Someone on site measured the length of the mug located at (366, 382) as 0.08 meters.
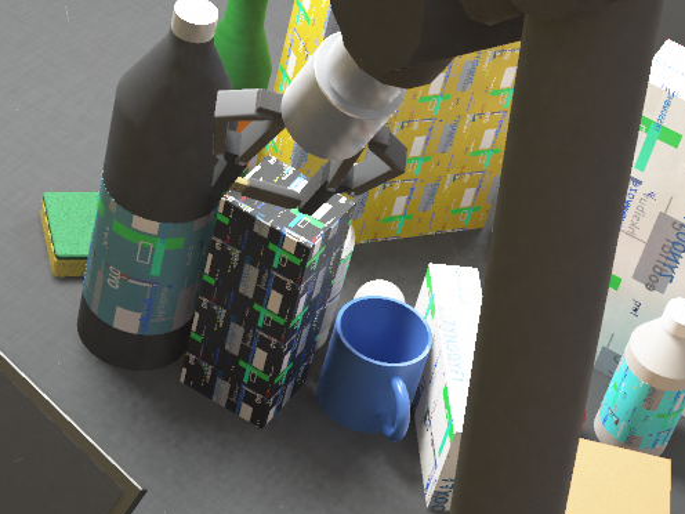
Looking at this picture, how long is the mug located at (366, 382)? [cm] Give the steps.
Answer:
Actual span ≈ 8.0 cm, as given
There's nothing to calculate: the length is 8.0 cm.
